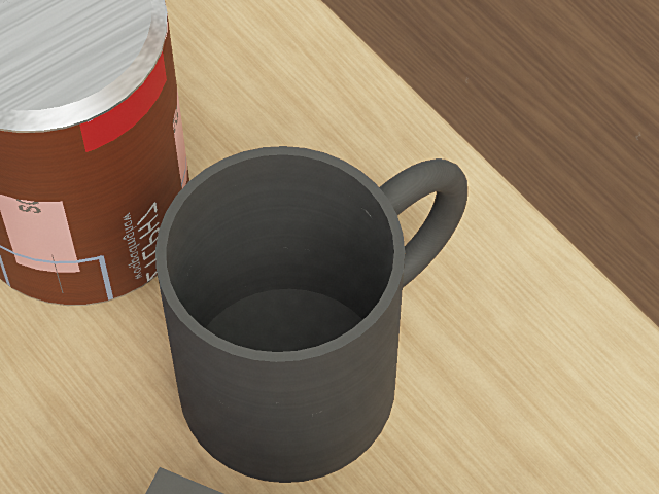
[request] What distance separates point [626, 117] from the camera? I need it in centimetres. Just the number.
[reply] 155.3
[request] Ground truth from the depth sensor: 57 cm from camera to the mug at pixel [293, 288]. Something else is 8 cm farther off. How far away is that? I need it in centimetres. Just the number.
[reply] 65
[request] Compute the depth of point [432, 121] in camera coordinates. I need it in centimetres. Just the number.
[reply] 60.8
